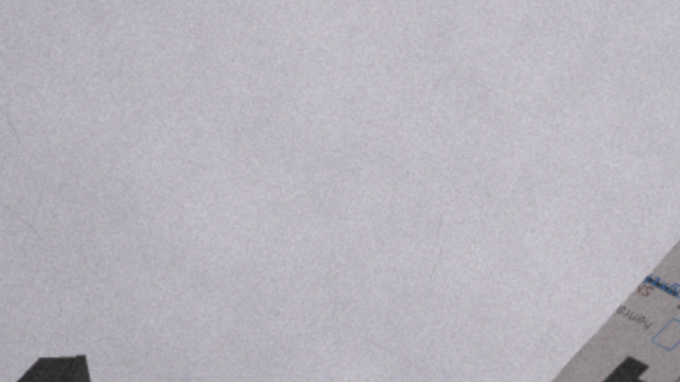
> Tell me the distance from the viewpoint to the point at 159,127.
Its depth is about 30.9 centimetres.
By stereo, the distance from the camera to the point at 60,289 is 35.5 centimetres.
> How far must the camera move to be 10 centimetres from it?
That comes to 25.5 centimetres.
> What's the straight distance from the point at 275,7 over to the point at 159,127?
It comes to 7.2 centimetres.
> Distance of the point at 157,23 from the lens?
The depth is 29.6 centimetres.
